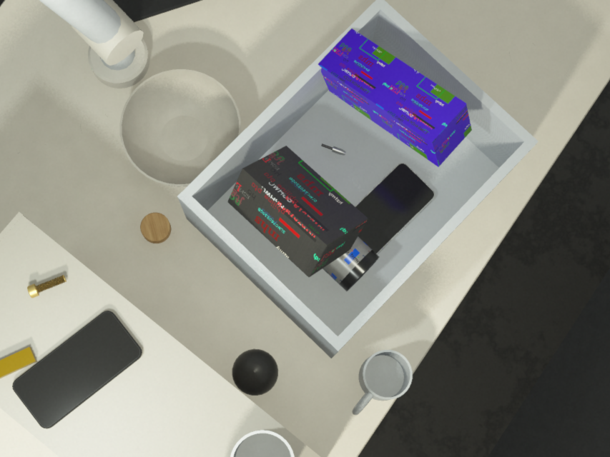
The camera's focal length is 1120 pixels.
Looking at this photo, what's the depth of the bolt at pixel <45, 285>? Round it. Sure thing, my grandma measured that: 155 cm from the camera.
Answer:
Based on your figure, 155 cm.
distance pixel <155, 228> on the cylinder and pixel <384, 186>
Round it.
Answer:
It comes to 40 cm.
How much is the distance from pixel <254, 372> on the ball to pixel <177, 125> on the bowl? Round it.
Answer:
Straight line: 46 cm.
